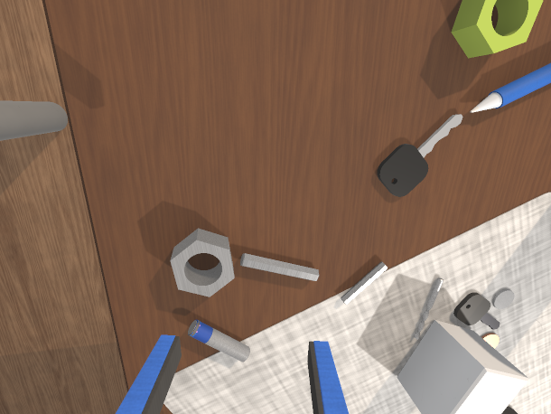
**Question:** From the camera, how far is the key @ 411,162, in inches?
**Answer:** Relative to the camera, the key @ 411,162 sits at a depth of 7 inches.

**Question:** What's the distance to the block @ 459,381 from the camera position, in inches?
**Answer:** The block @ 459,381 sits 8 inches from the camera.

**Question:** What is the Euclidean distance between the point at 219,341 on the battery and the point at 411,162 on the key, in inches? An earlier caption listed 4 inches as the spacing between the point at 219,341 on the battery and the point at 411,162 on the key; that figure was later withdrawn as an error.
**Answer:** Measured in 3D, the distance from the point at 219,341 on the battery to the point at 411,162 on the key is 6 inches.

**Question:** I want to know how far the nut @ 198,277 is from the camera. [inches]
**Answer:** The distance from the camera to the nut @ 198,277 is 7 inches.

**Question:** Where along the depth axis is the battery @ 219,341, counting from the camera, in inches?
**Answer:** The camera depth at the battery @ 219,341 is 7 inches.

